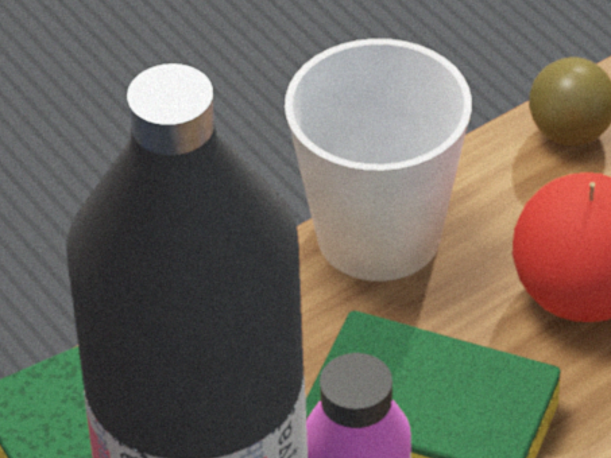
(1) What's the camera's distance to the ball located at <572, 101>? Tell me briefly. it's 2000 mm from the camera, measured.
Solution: The camera is 2000 mm from the ball located at <572, 101>.
